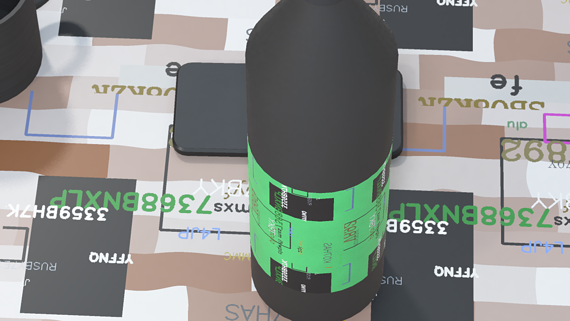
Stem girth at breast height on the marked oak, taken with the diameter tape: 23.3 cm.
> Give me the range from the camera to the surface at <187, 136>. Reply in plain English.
Along the camera's viewing axis, the surface at <187, 136> is 145.4 cm out.
